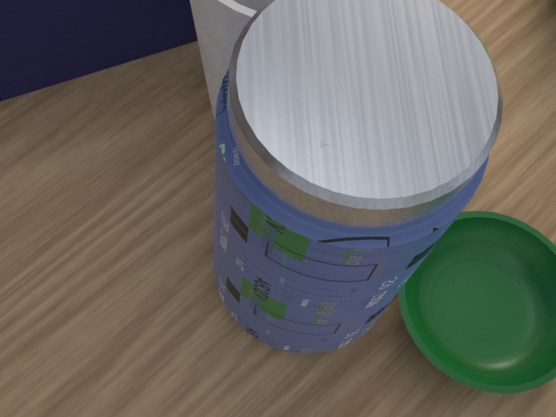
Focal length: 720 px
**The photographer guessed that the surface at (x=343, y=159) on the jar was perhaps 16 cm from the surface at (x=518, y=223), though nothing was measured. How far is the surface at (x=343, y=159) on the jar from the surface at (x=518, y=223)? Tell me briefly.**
Around 17 cm.

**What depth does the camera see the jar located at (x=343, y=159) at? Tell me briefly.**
Roughly 18 cm from the viewpoint.

